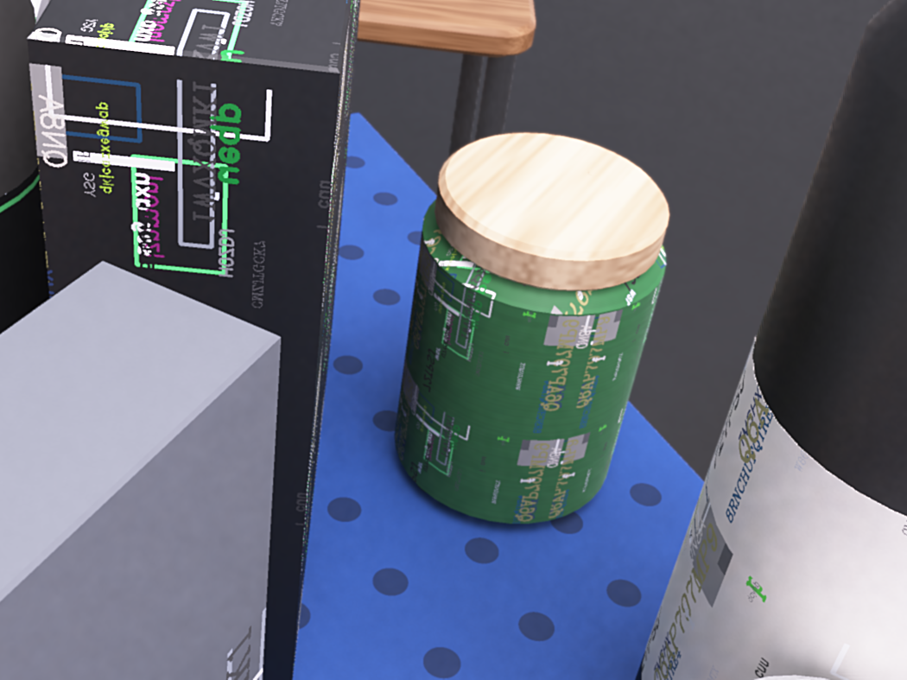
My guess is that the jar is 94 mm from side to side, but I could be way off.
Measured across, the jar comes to 78 mm.
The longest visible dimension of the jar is 136 mm.
